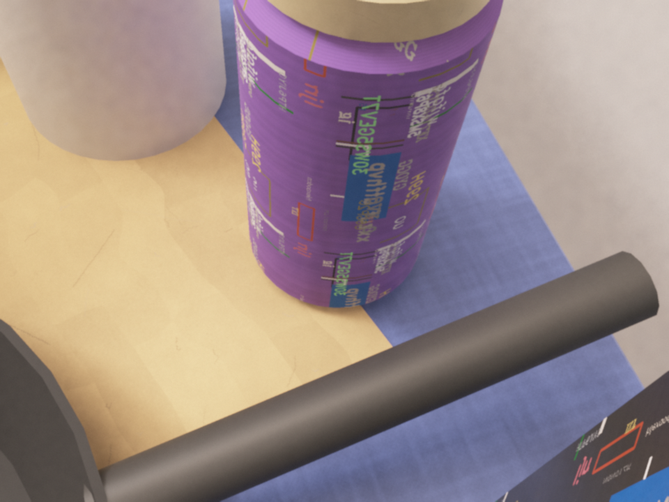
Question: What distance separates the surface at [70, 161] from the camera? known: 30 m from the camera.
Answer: 30 m can't be right. It looks like about 30.5 centimeters.

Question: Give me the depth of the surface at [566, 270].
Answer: about 29.6 centimeters

